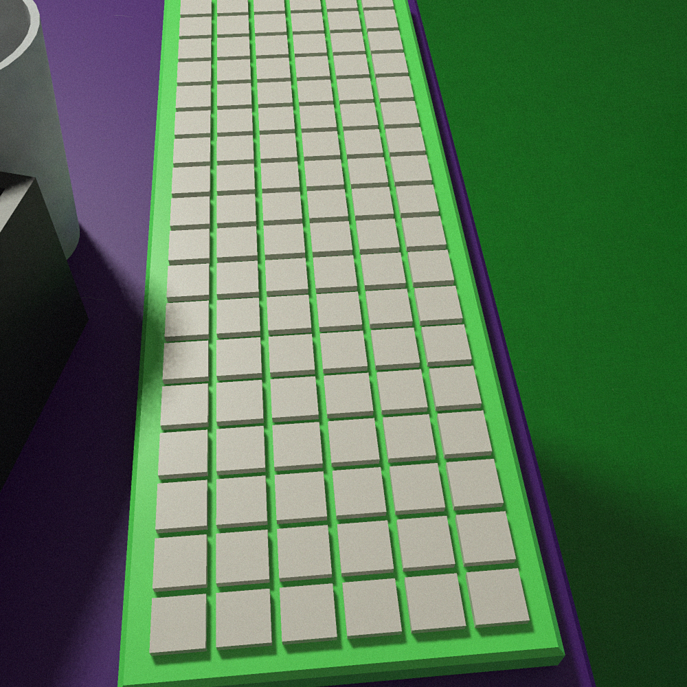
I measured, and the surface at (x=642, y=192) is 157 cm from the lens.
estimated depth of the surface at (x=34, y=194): 27 cm
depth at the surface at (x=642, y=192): 157 cm
